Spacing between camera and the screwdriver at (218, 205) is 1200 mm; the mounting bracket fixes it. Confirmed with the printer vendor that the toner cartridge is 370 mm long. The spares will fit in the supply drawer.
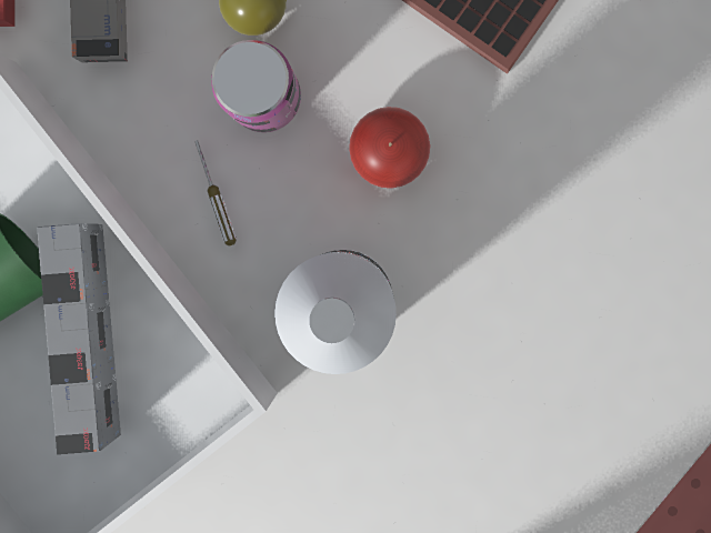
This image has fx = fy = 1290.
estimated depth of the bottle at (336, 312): 889 mm
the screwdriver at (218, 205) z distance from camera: 1200 mm
